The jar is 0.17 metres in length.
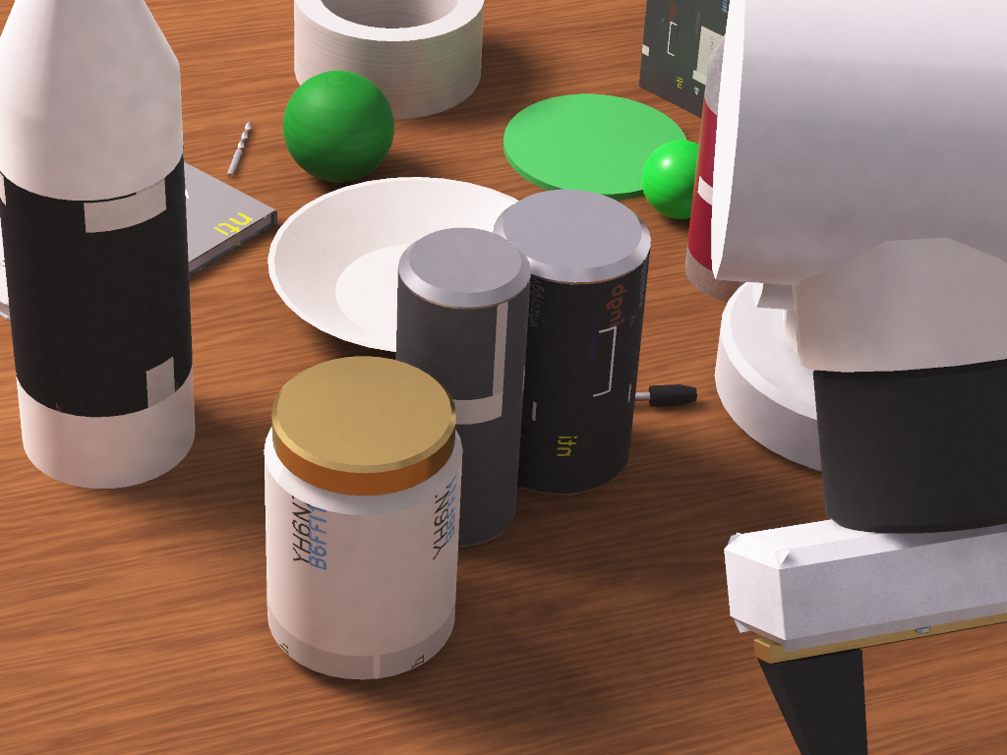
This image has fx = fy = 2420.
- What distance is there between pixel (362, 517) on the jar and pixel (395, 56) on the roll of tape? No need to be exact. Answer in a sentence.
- The distance from pixel (362, 517) on the jar to pixel (395, 56) on the roll of tape is 0.57 metres.
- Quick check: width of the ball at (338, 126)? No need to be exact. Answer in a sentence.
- In reality, the ball at (338, 126) is 0.07 metres wide.
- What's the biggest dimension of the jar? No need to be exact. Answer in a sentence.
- The overall length of the jar works out to 0.17 metres.
